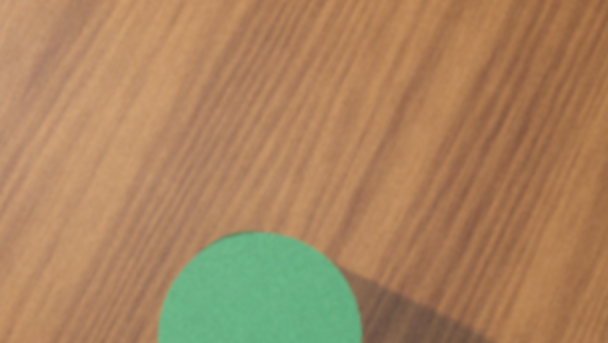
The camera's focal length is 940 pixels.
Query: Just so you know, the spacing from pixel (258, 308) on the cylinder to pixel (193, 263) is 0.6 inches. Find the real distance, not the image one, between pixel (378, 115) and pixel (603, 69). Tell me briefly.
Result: 2.6 inches
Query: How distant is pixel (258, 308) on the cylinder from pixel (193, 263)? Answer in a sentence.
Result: The answer is 0.6 inches.
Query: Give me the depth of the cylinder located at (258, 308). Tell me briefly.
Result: 7.2 inches from the camera.
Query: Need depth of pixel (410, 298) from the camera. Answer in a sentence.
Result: It's 10.3 inches away.
